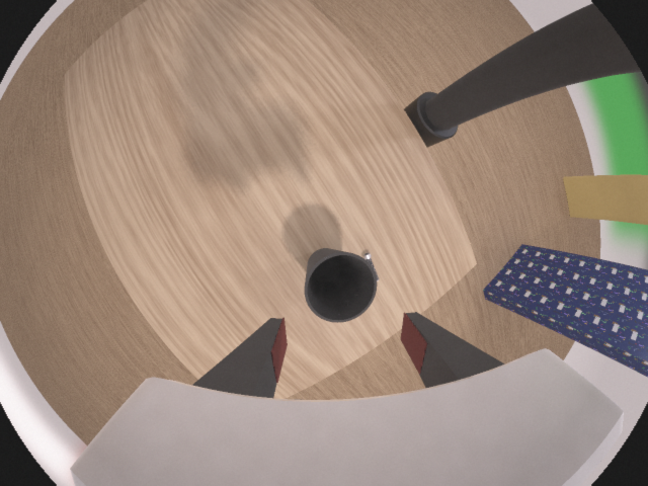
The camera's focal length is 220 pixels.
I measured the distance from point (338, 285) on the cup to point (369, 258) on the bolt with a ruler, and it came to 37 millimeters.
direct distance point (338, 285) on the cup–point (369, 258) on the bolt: 37 millimeters
